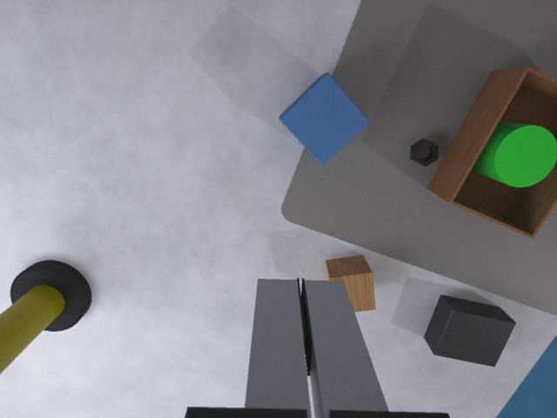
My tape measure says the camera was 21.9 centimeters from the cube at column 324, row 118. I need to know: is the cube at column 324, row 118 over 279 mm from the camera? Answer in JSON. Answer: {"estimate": false}
